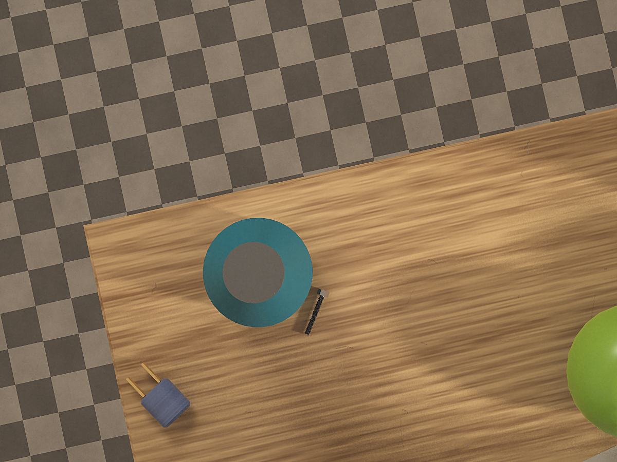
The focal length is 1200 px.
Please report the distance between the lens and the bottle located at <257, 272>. 58.5 cm
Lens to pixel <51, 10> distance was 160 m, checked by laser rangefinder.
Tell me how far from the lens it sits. 160 m can't be right. It looks like about 163.2 cm.
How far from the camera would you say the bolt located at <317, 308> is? 73.7 cm
